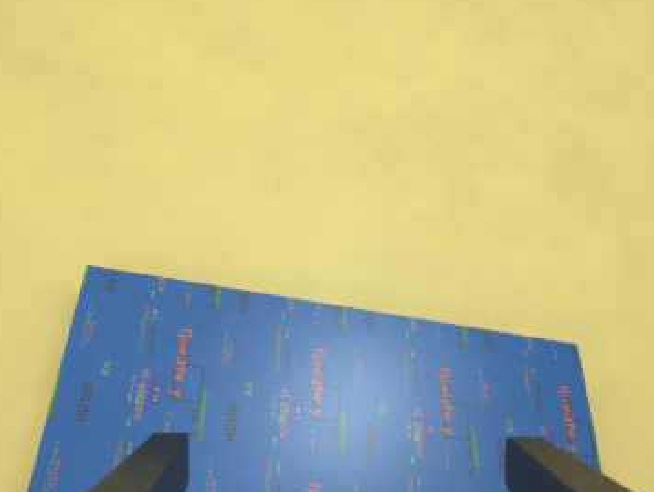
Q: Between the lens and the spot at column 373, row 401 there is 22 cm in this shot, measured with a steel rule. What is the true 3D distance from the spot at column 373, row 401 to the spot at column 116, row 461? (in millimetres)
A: It comes to 82 mm.
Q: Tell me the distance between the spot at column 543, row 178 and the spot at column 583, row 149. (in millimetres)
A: I get 35 mm.
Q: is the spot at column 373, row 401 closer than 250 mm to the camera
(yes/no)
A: Yes
